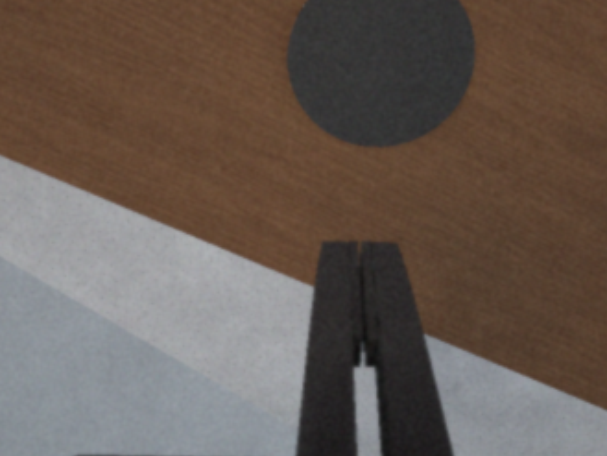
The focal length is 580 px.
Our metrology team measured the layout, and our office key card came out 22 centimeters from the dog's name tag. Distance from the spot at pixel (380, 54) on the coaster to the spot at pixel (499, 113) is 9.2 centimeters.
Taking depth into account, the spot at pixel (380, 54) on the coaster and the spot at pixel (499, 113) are 9.2 centimeters apart.
